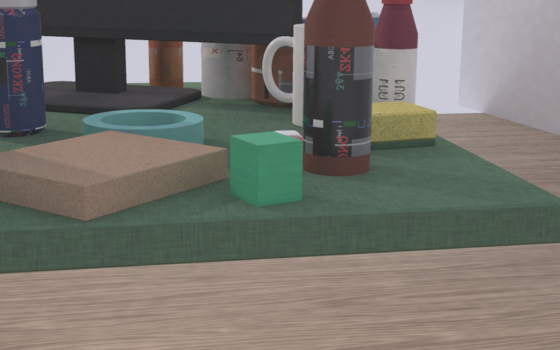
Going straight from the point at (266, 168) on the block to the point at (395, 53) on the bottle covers 30.3 cm.
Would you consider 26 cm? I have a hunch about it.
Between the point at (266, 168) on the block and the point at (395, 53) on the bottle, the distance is 30.3 cm.
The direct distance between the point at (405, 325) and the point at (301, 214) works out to 184.6 cm.
